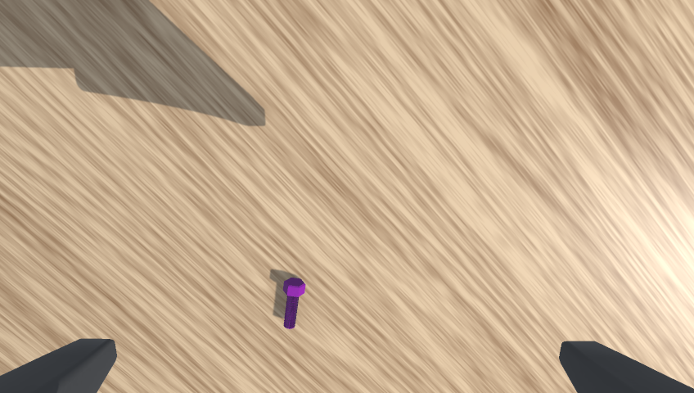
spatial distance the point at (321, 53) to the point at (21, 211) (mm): 136
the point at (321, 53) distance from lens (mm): 161
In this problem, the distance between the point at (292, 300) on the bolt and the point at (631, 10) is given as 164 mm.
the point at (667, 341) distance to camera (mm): 192
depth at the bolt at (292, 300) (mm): 182
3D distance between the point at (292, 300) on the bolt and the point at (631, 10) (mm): 164
